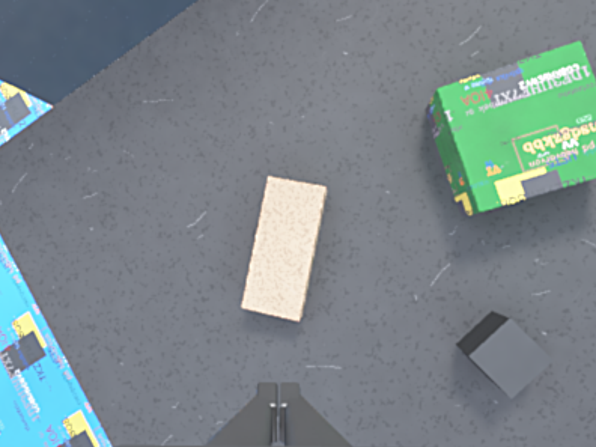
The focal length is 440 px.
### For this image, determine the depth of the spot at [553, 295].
387 millimeters

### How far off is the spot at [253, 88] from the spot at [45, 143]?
228 millimeters

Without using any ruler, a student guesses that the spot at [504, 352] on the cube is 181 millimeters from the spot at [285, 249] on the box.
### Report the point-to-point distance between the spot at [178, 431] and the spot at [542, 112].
419 millimeters

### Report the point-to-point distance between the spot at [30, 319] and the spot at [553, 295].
1350 millimeters

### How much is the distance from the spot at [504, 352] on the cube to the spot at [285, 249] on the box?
191 millimeters

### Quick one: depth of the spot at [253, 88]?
426 millimeters

